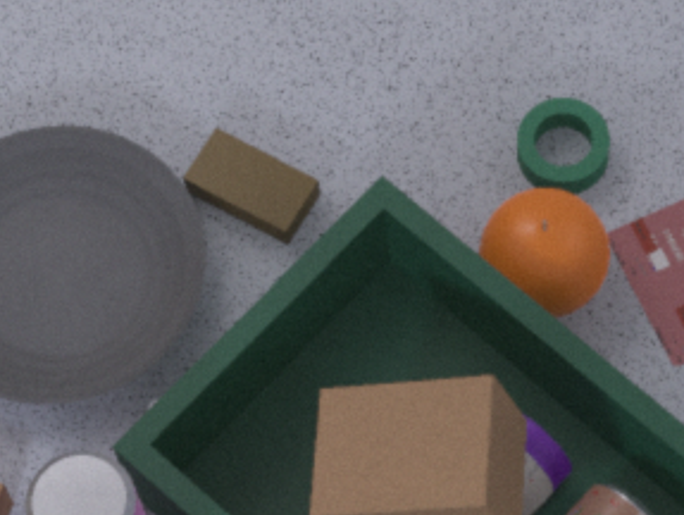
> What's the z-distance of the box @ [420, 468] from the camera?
Estimated at 1.42 meters.
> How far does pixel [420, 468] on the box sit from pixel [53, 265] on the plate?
About 0.27 meters, straight-line.
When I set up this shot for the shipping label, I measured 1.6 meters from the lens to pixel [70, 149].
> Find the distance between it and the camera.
1.6 meters.
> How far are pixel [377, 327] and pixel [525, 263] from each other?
It comes to 0.1 meters.
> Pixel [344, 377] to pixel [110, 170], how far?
0.17 meters
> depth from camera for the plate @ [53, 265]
It's 1.59 meters away.
